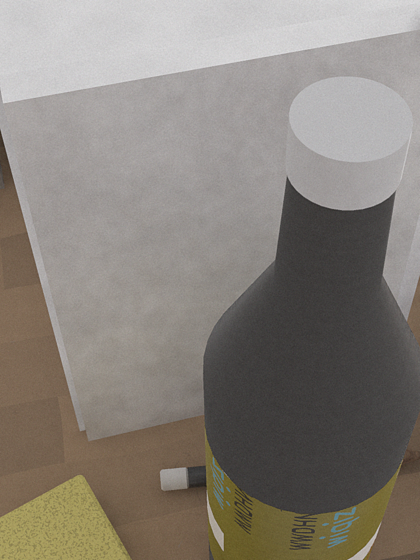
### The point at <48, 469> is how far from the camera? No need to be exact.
Approx. 50 centimetres.

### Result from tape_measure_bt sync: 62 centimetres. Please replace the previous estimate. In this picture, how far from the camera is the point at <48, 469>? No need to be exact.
62 centimetres.

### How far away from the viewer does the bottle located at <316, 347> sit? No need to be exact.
Approx. 34 centimetres.

